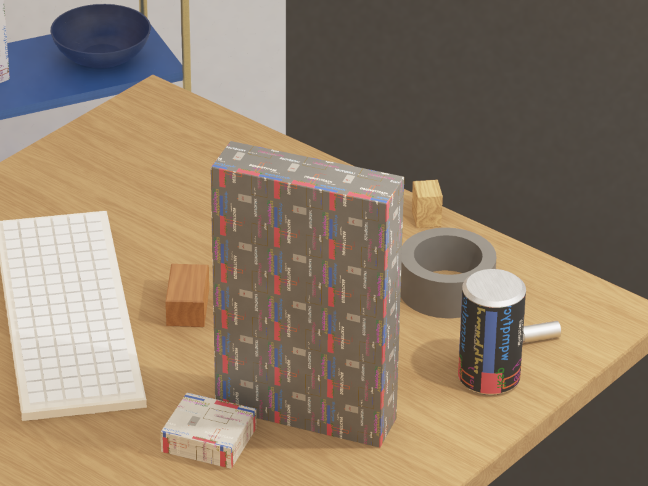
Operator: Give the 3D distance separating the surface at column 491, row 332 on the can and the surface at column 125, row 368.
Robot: 0.39m
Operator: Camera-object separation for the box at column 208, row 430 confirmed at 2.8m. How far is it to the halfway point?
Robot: 1.4m
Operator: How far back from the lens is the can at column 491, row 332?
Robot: 2.85m
